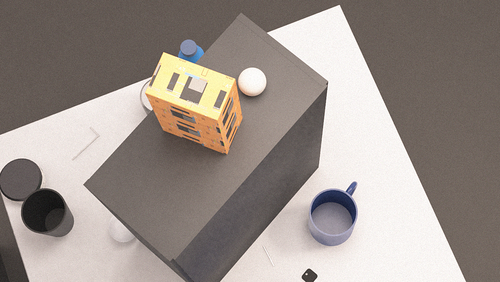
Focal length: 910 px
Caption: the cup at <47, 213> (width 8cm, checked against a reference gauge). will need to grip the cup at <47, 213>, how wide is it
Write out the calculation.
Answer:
Real size ~ 8.0 cm (given)
There's nothing to calculate: the width is 8.0 cm.
